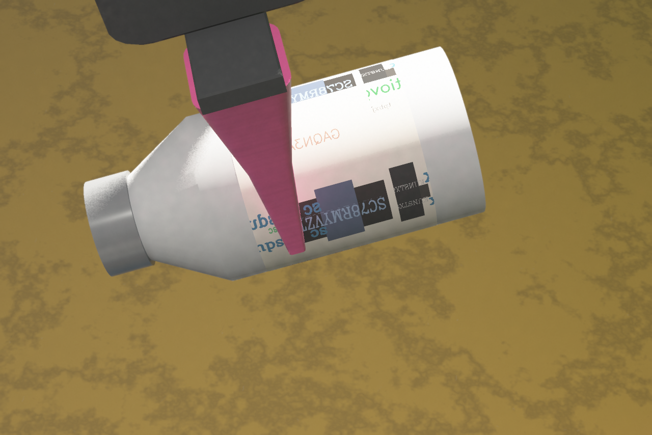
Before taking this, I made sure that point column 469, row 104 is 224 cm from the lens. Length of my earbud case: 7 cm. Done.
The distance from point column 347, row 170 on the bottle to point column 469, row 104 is 188 cm.
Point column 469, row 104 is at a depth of 224 cm.
